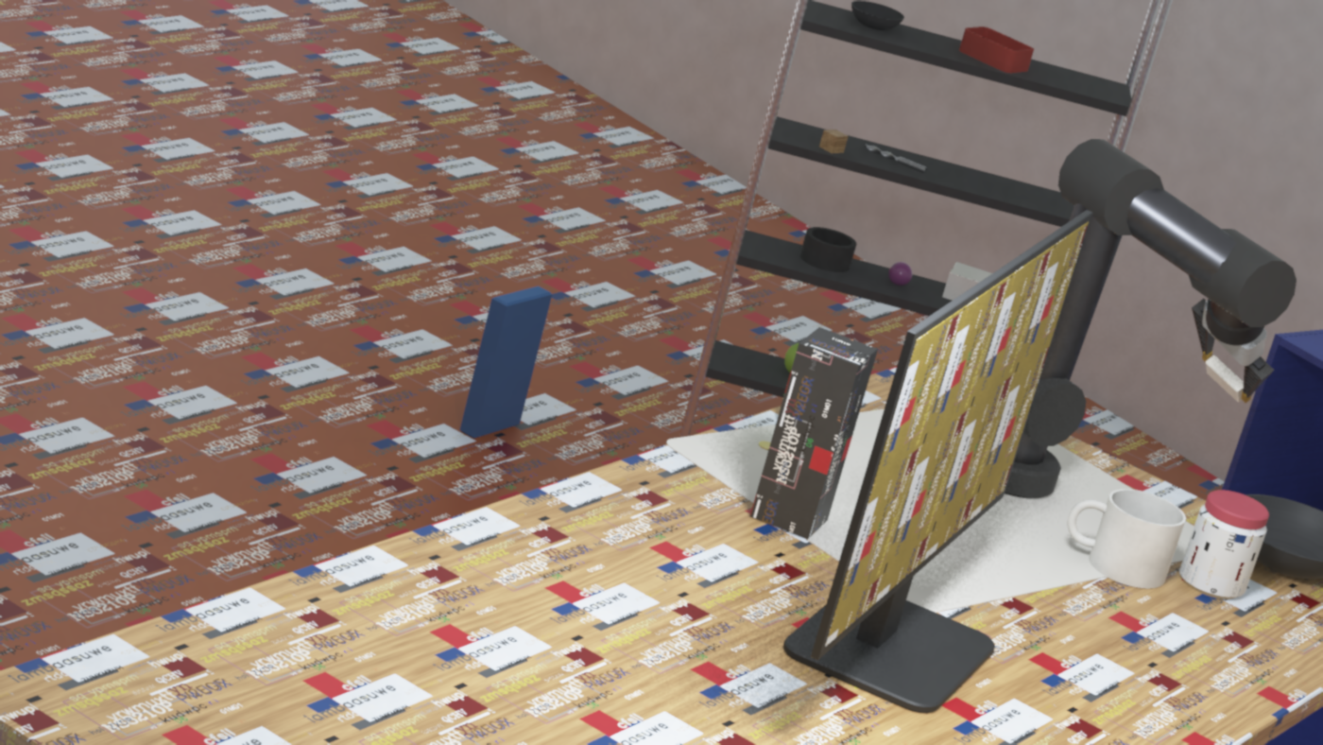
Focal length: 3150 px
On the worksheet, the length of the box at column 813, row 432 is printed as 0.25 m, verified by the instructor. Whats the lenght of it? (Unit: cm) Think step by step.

Real size = 25.0 cm, as given
There's nothing to calculate: the length is 25.0 cm.
